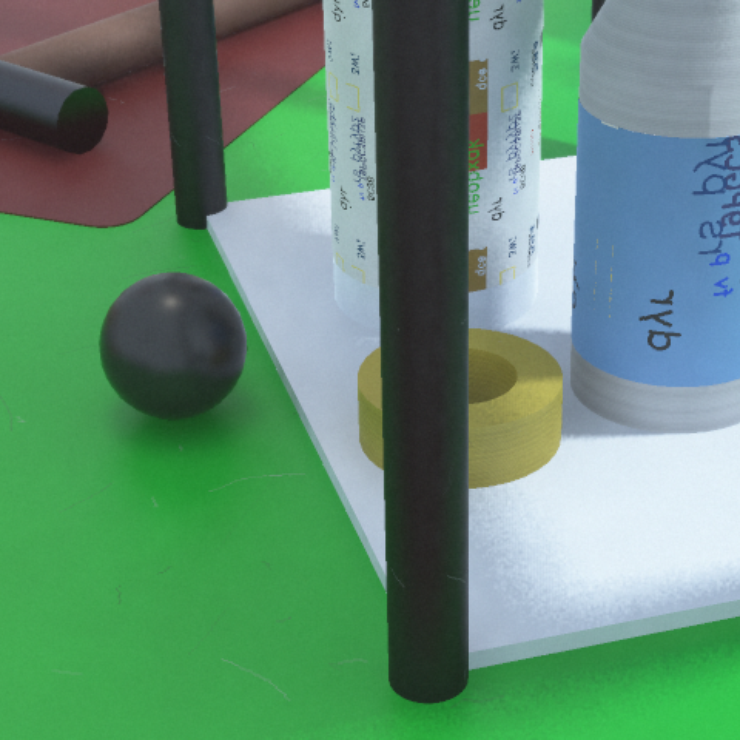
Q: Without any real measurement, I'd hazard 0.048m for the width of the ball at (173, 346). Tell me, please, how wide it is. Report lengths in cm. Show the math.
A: Depth ≈ 52.2 cm
Opposite edges: (99, 346), (245, 346)
Span in pixels = 245 - 99 = 146 px
Focal length ≈ 1830 px
Real span = depth × span in pixels / focal length = 52.2 × 146 / 1830 = 4.2 cm
